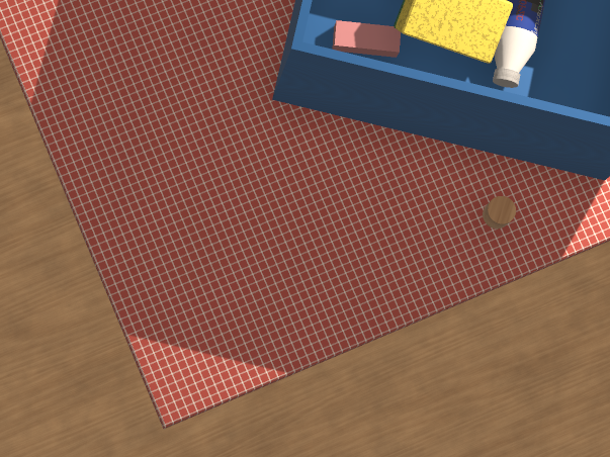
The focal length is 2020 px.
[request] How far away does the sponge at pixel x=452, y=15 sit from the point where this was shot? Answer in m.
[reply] 2.31 metres
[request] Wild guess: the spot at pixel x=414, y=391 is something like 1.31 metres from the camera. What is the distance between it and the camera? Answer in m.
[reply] 3.09 metres
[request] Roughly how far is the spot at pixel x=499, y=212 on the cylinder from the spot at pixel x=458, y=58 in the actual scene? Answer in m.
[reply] 0.2 metres
